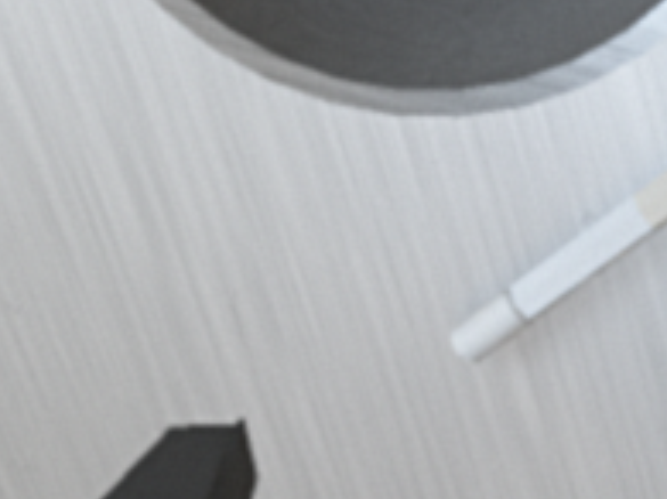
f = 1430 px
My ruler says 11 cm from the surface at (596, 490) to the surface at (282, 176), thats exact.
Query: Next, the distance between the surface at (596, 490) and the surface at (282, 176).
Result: 11 cm.
